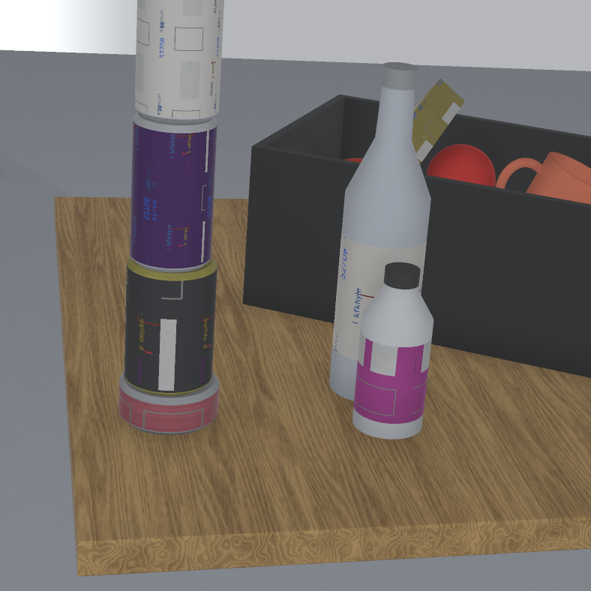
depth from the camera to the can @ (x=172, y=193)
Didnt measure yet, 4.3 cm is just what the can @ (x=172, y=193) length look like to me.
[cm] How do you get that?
Actual size ~ 12.2 cm
Edges: (168, 272), (175, 123)
Size in the image = sqrt((175 - 168)**2 + (272 - 123)**2) = 149 px
Focal length ~ 1400 px
Distance from the camera = focal length * actual size / size in the image = 1400 * 12.2 / 149 = 114.6 cm
